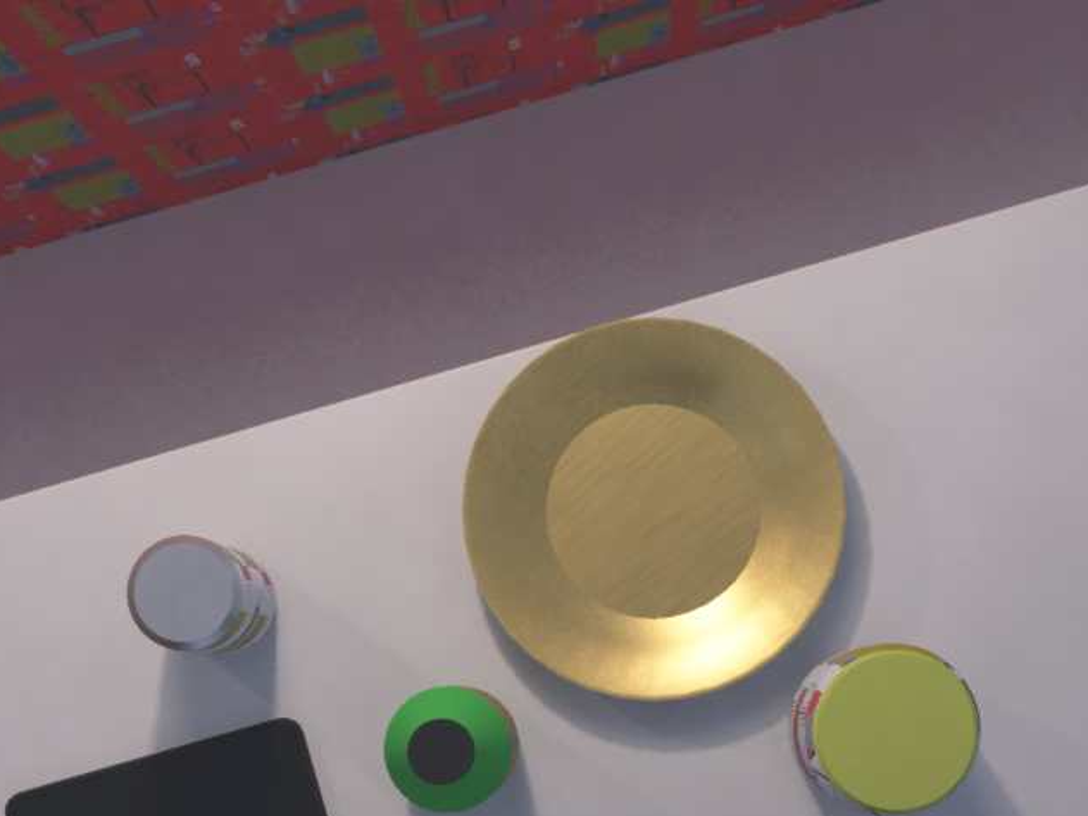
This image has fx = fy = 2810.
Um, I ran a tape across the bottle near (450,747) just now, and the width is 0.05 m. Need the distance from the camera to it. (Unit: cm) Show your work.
Real span ≈ 5.0 cm (as stated)
Opposite edges: (385, 749), (518, 749)
Span in the image = 518 − 385 = 133 px
Depth = focal length × real span / span in the image = 2810 × 5.0 / 133 = 105.6 cm
